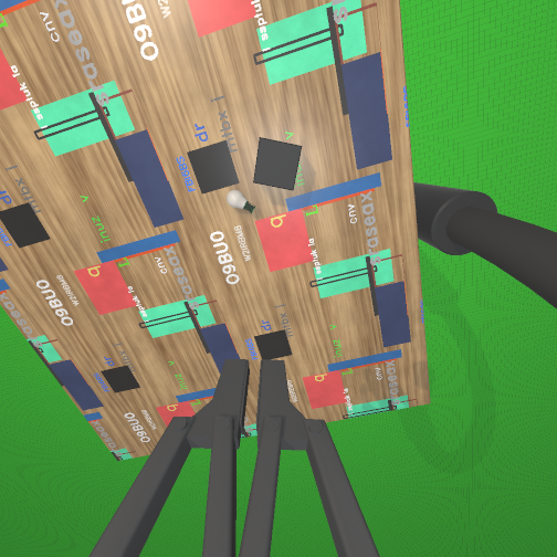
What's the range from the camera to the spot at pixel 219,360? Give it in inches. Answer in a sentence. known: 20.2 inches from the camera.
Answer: It's 20.2 inches away.
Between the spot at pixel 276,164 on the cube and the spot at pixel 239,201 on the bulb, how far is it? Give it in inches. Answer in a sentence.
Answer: I get 3 inches.
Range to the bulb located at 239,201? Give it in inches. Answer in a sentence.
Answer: It's 15.2 inches away.
